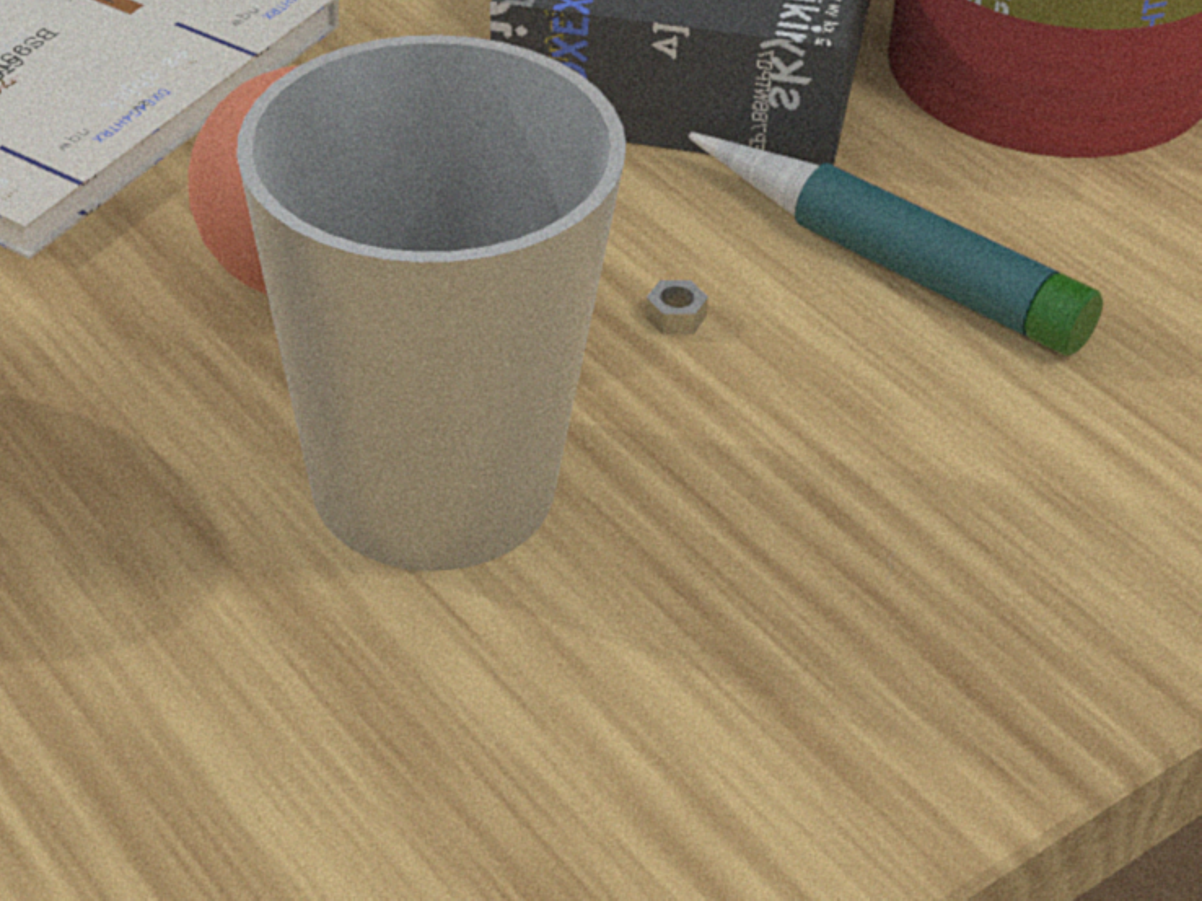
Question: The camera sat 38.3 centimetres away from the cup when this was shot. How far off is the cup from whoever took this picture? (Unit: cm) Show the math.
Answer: Distance = 38.3 cm (as stated)
So the depth is 38.3 cm.
